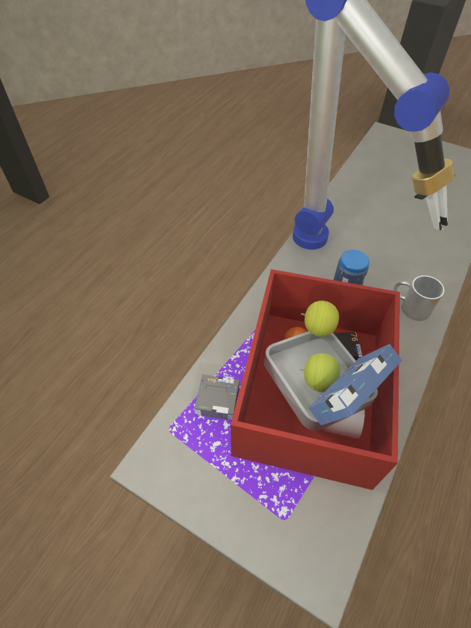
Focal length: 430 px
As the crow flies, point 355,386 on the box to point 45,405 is 51.9 inches.
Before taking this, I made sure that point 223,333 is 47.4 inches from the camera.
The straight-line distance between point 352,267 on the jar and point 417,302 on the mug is 8.1 inches.
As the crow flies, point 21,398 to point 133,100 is 97.8 inches.
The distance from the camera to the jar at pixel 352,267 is 46.2 inches.
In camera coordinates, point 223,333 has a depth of 47.4 inches.
